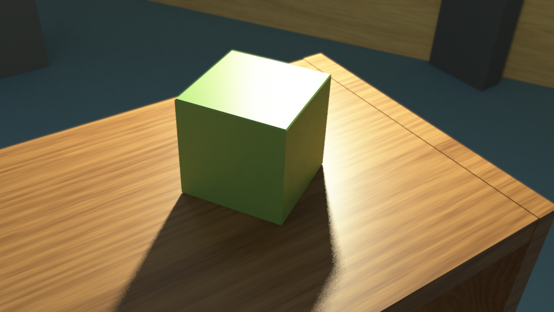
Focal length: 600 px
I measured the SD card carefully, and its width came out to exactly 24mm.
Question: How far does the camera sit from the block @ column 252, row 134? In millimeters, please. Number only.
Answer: 270

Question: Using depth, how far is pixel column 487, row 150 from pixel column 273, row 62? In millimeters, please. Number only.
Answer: 2129

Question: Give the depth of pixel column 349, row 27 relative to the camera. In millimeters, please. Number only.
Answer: 2931

